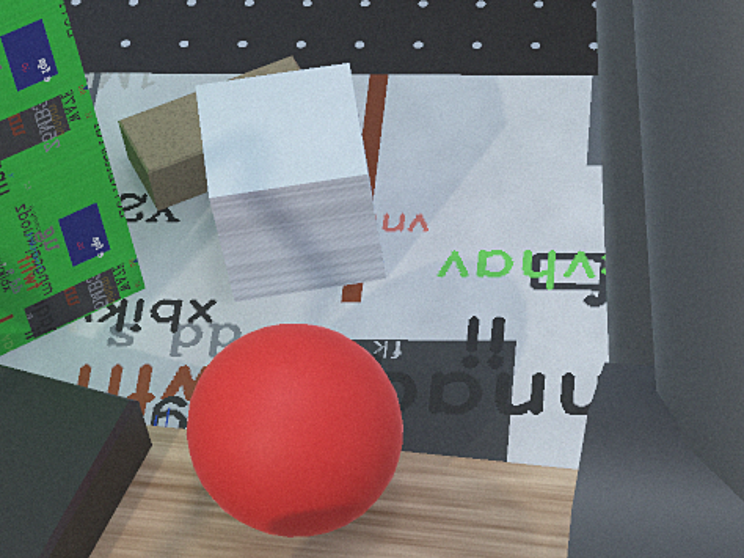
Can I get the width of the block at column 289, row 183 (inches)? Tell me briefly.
I'd say 2 inches.
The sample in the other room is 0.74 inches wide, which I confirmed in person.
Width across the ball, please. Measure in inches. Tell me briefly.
About 2.6 inches across.
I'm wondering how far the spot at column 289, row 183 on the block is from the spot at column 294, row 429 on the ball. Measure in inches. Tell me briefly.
approx 4.3 inches
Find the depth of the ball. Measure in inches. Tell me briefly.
32.8 inches.
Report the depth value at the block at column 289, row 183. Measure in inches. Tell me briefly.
It's 35.5 inches away.
